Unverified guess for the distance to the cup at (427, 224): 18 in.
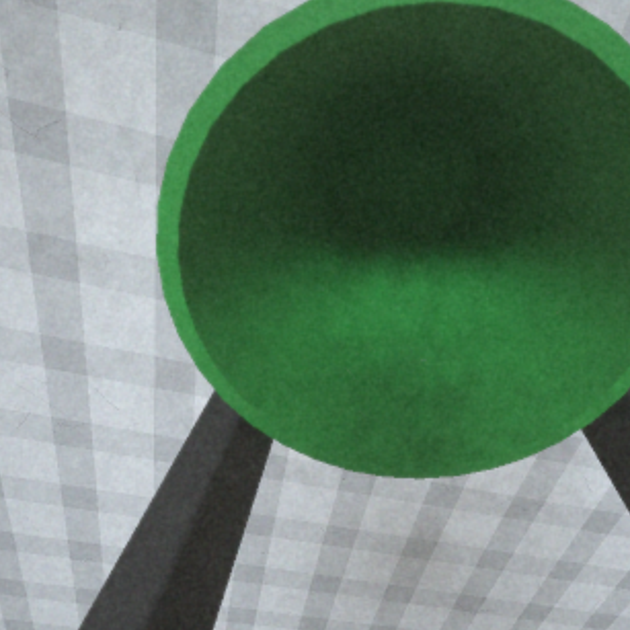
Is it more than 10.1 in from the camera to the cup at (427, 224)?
No
